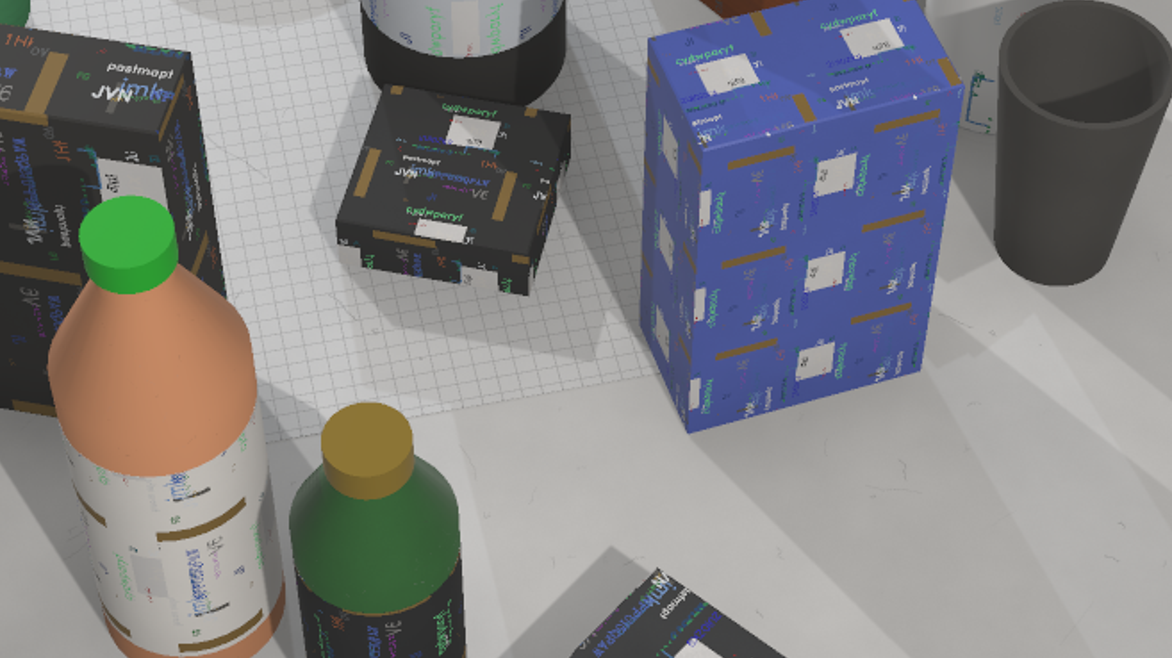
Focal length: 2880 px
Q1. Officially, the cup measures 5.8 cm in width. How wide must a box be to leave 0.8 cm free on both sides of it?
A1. It works out to 7.4 cm.

